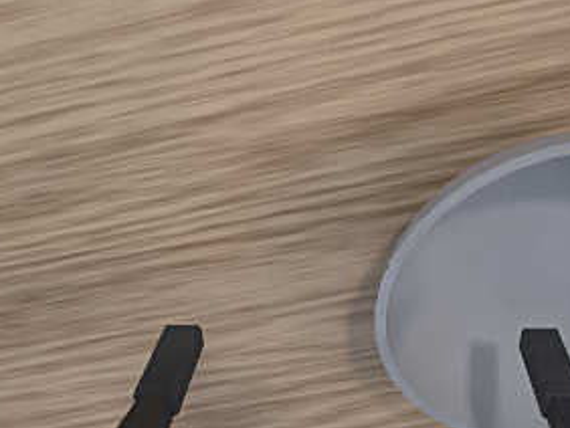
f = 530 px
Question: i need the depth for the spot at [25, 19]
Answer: 14.2 cm

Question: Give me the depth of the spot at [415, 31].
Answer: 12.9 cm

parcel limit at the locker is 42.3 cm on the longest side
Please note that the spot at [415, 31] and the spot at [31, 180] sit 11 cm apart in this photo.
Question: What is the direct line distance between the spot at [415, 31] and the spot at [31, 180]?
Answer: 11 cm

